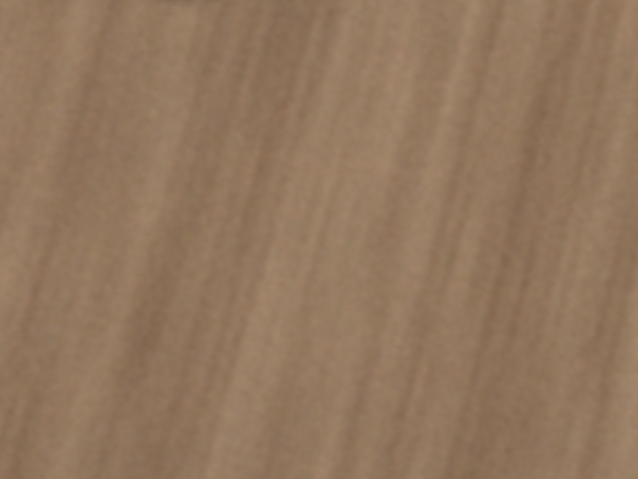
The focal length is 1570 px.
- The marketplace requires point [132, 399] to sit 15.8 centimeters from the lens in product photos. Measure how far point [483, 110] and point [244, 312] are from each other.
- 5.4 centimeters
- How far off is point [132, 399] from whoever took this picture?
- 25.5 centimeters
